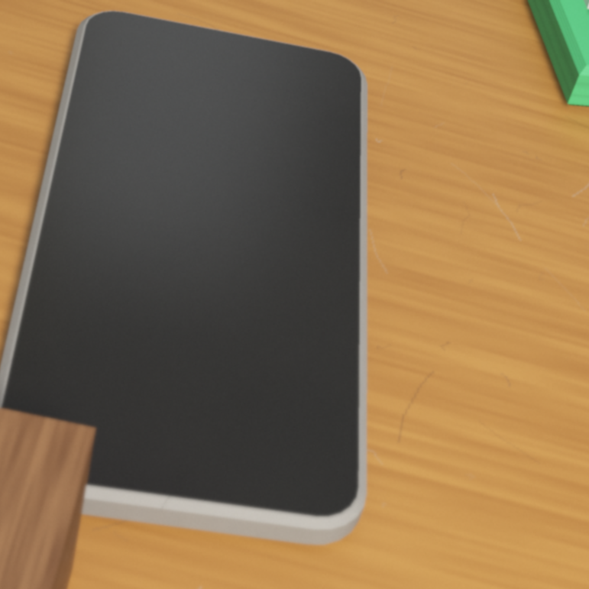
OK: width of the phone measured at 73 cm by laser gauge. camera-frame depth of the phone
about 333 mm
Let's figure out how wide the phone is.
That 73 cm doesn't fit this picture. I'd estimate 73 mm.
